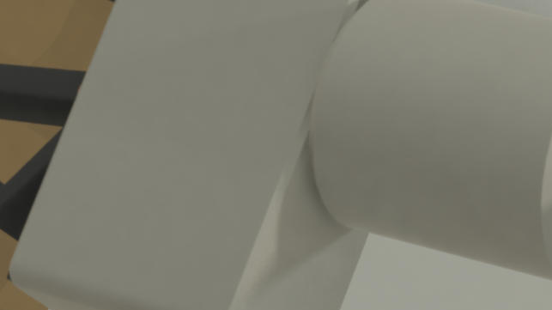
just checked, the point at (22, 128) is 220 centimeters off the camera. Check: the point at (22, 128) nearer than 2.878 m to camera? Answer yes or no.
yes
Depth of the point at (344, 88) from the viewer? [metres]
0.752
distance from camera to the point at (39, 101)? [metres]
0.806
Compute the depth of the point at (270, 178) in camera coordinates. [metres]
0.758
